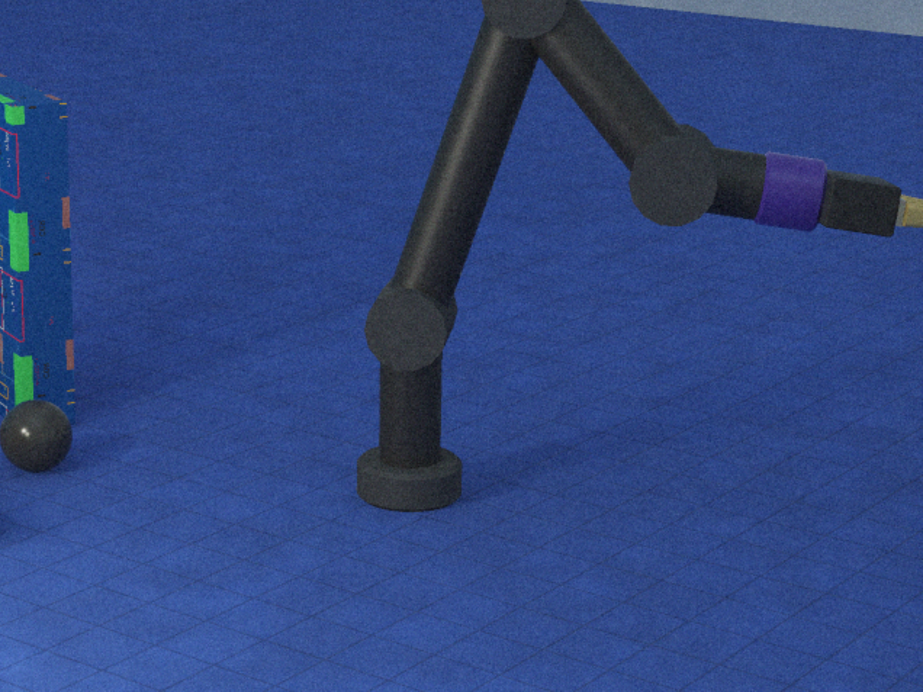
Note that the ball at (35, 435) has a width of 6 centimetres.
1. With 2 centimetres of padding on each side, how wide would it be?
That would be 10 centimetres.
